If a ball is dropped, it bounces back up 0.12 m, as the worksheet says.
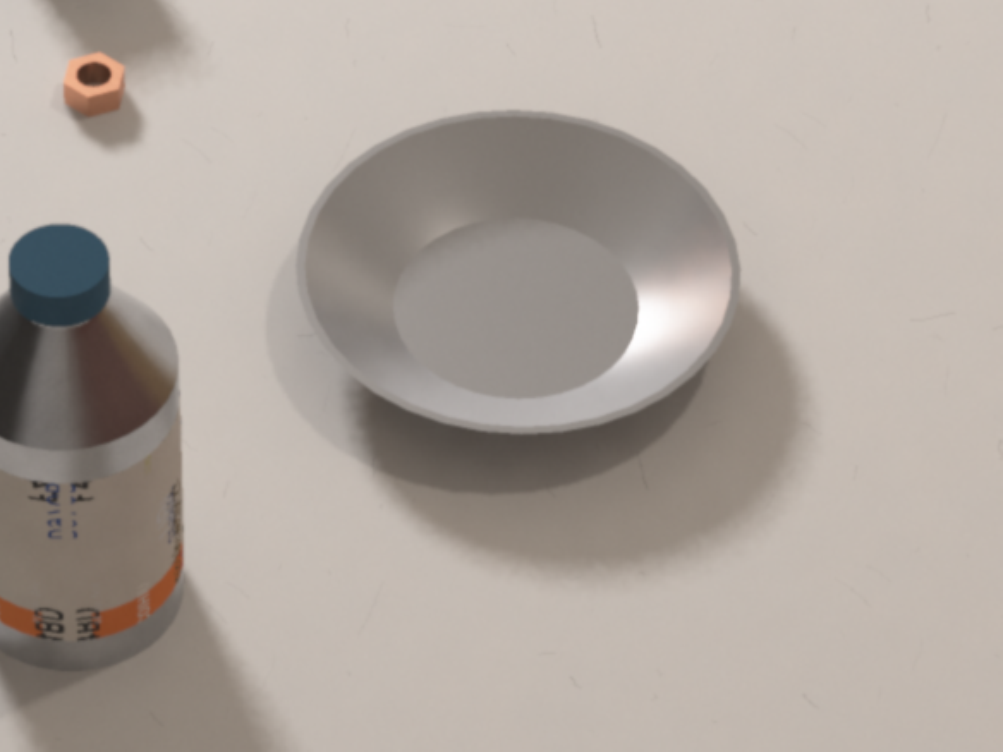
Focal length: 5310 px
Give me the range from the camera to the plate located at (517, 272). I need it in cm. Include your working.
Physical size ≈ 14.5 cm
Opposite edges: (297, 272), (739, 272)
Apparent size = 739 - 297 = 442 px
Distance = focal length × physical size / apparent size = 5310 × 14.5 / 442 = 174.2 cm
